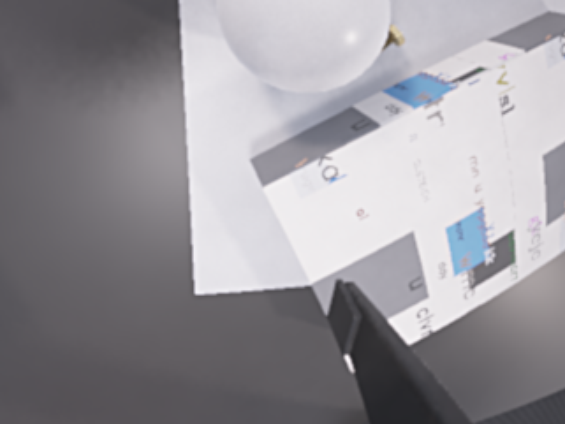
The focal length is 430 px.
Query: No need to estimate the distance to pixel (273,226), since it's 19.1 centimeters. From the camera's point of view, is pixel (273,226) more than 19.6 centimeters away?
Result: No.
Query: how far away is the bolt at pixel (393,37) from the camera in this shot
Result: The camera is separated from the bolt at pixel (393,37) by 15.8 centimeters.
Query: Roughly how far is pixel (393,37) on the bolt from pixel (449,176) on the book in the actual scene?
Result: The straight-line distance between pixel (393,37) on the bolt and pixel (449,176) on the book is 5.8 centimeters.
